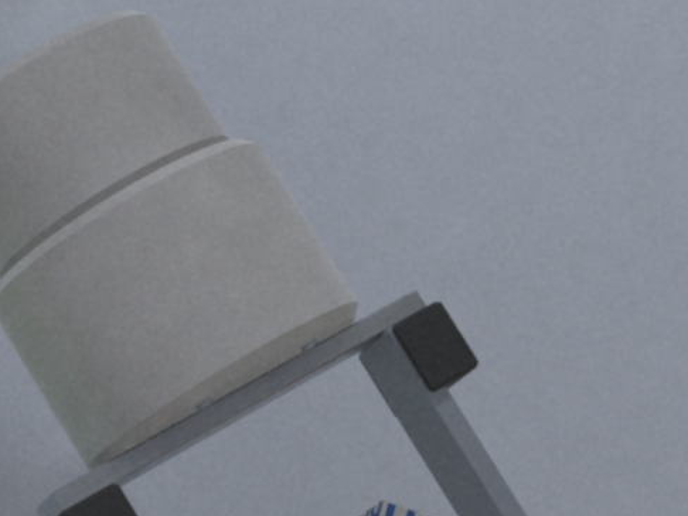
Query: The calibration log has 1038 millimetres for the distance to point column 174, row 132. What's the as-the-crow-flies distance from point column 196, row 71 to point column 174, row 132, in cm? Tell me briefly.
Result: I get 24.8 centimetres.
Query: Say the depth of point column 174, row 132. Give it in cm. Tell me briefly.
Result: That's 103.8 centimetres.
